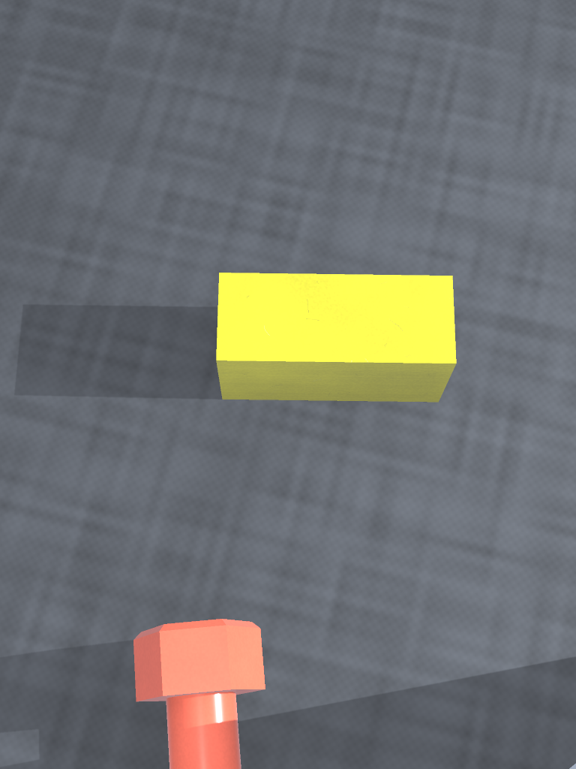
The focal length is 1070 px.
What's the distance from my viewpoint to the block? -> 31 cm
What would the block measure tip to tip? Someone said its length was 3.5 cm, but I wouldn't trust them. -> 6.9 cm
